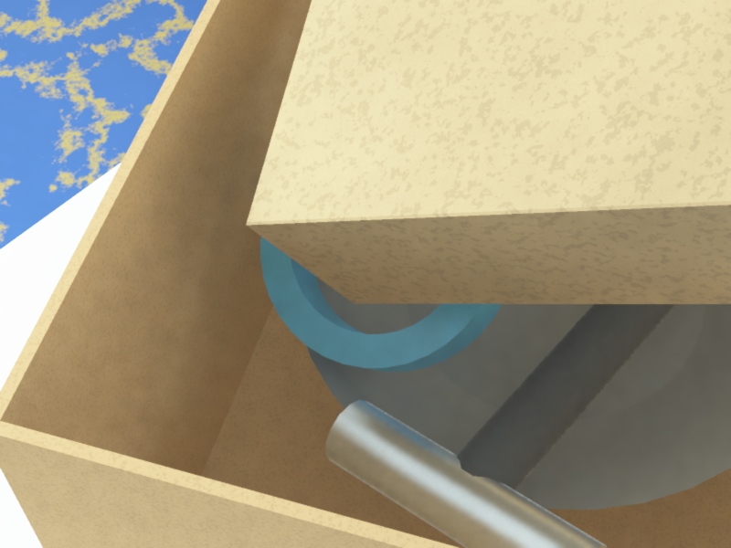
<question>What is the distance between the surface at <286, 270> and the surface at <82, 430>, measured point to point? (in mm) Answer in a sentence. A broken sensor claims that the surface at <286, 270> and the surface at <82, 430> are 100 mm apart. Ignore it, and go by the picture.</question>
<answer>Going straight from the surface at <286, 270> to the surface at <82, 430> covers 115 mm.</answer>
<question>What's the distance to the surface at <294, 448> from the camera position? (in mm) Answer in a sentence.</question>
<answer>Seen from the camera, the surface at <294, 448> lies at a depth of 668 mm.</answer>
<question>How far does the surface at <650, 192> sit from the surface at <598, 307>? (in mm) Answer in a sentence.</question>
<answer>A straight line from the surface at <598, 307> to the surface at <650, 192> would be 164 mm long.</answer>
